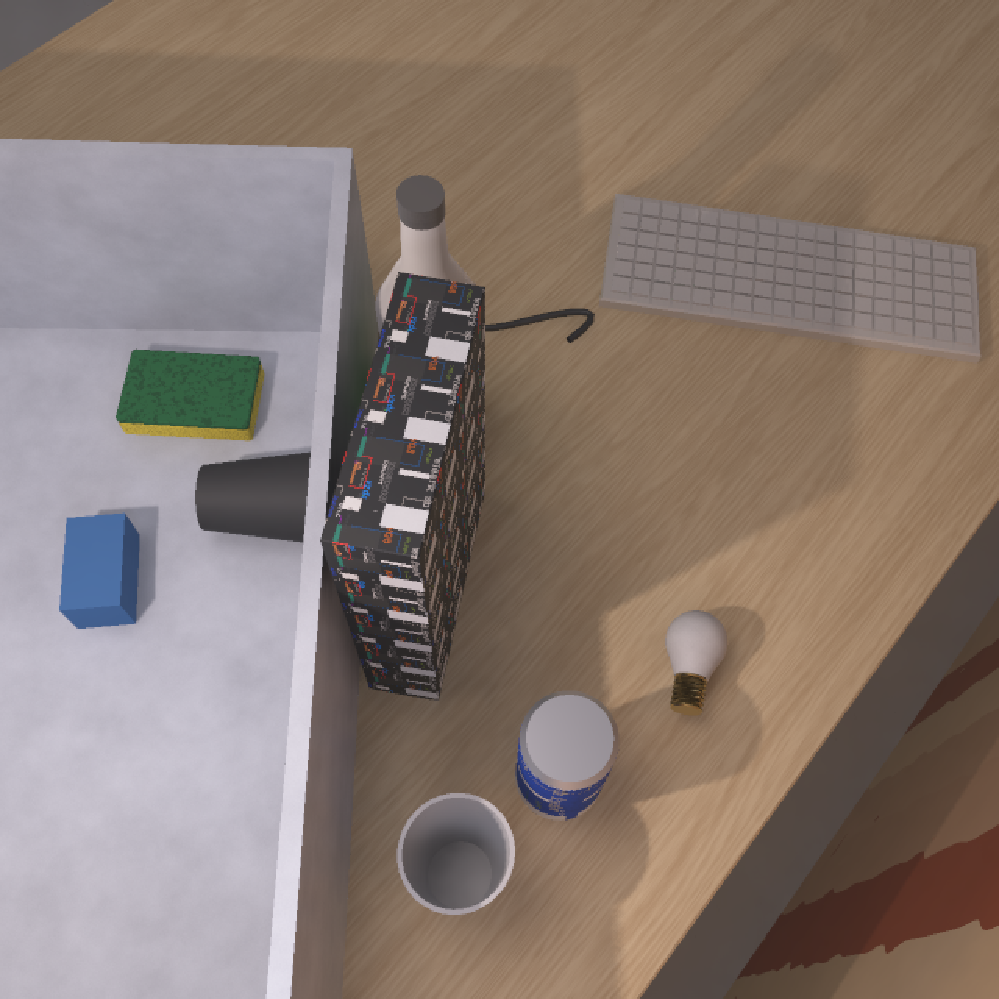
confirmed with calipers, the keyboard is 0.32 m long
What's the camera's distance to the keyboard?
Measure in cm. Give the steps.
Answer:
Physical size ≈ 32.0 cm (as stated)
Endpoints: (608, 250), (977, 305)
Size in the image = √((977 - 608)² + (305 - 250)²) = 373 px
Focal length ≈ 1090 px
Depth = focal length · physical size / size in the image = 1090 · 32.0 / 373 = 93.5 cm
